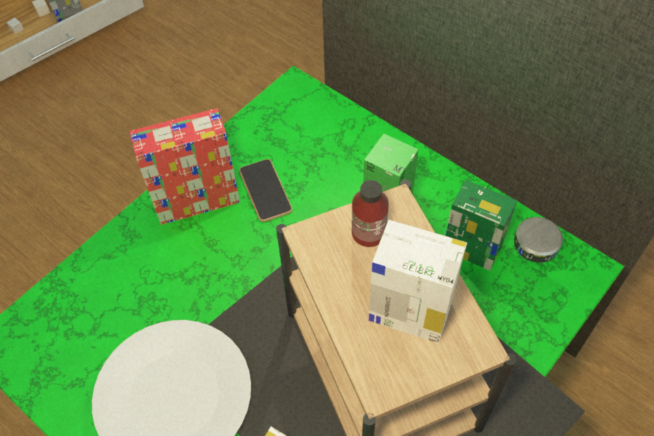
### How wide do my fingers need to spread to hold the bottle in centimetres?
5 cm

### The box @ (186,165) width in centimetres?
15.8 cm

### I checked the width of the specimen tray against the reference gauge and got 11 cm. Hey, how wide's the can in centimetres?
8.3 cm

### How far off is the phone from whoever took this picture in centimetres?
150.3 cm

